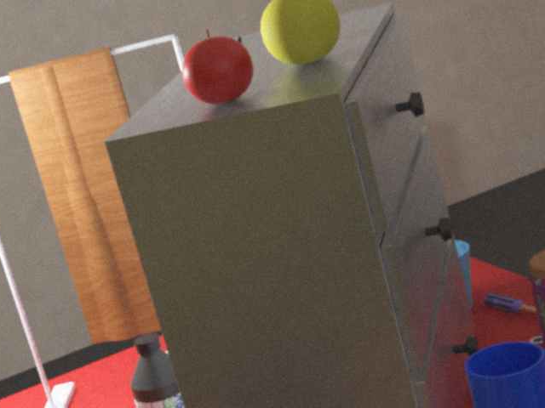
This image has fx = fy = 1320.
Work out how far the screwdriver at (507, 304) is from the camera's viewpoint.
Roughly 5.8 feet.

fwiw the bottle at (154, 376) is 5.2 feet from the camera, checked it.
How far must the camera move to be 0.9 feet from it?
That would be 4.3 feet.

